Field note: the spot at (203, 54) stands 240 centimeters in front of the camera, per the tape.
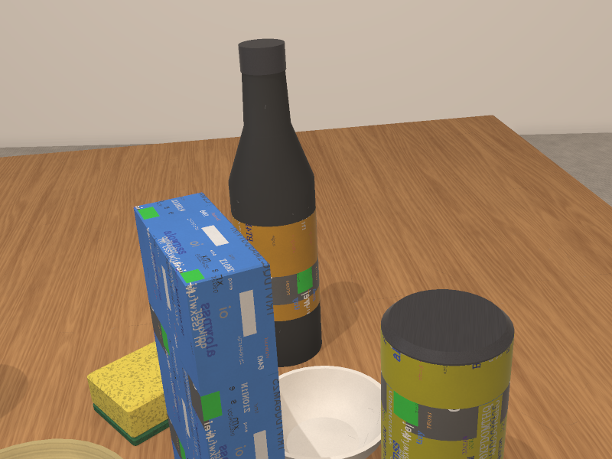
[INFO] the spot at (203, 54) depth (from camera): 240 centimeters
